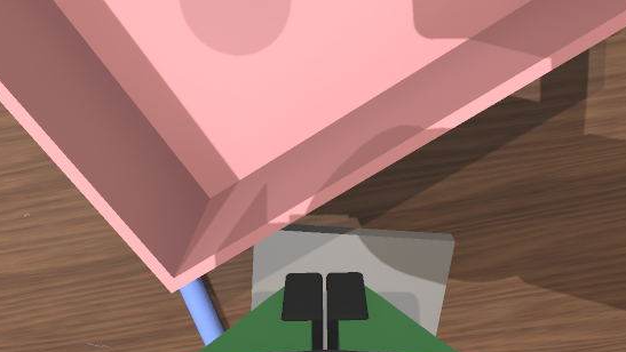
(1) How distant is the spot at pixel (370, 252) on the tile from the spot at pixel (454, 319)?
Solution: 5.6 cm
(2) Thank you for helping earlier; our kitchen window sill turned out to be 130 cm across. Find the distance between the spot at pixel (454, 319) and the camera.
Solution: 21.8 cm
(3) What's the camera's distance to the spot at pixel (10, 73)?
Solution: 12.5 cm
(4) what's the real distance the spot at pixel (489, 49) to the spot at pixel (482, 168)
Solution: 5.8 cm
